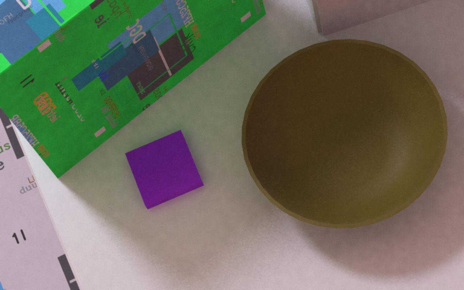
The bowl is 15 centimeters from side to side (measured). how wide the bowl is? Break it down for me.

Actual size = 15.0 cm (from the question)
No estimate is needed, so the answer is 15.0 cm.
